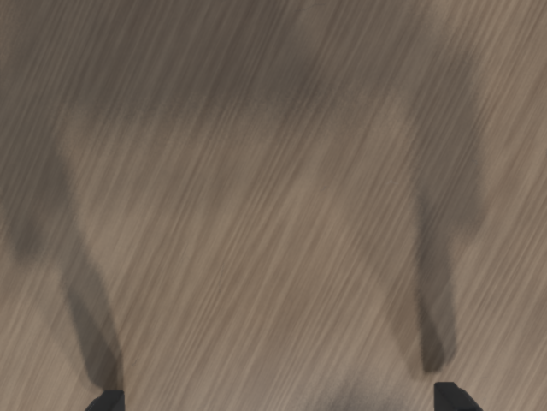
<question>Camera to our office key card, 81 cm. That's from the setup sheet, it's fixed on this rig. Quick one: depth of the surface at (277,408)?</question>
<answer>17.2 cm</answer>
